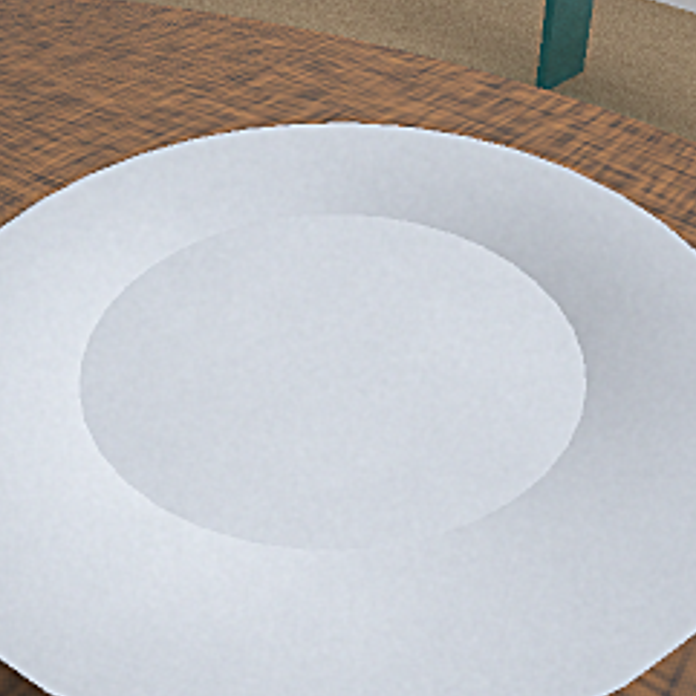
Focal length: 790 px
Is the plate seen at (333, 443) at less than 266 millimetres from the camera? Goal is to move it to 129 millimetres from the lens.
Yes
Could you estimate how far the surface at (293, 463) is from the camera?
168 millimetres
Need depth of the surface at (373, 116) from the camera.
323 millimetres
